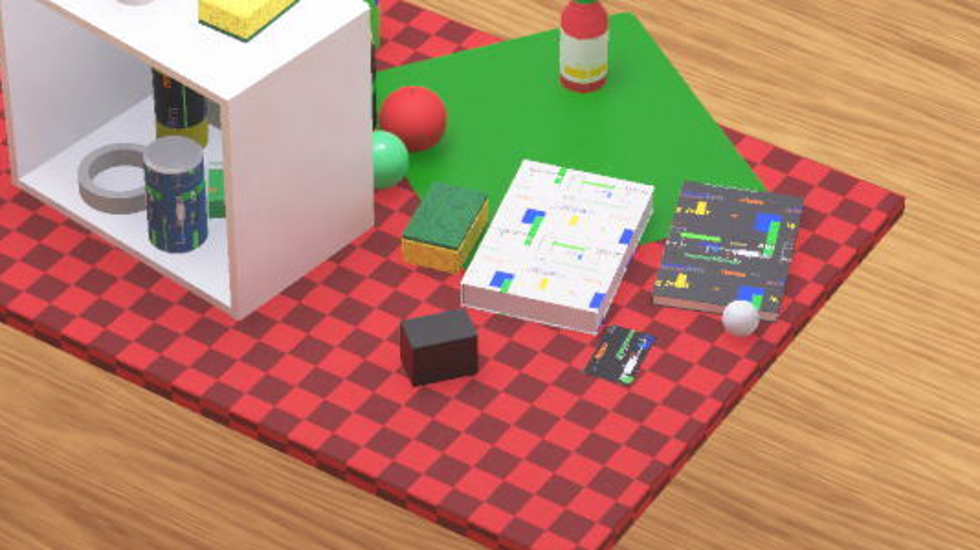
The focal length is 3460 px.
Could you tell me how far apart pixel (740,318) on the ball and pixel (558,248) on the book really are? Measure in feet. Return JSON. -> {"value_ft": 0.7}
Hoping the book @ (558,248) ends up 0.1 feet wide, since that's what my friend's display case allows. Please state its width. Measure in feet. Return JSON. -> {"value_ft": 0.5}
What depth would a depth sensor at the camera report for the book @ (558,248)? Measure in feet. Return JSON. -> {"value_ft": 12.5}
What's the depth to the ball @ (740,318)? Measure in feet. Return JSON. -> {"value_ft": 12.2}
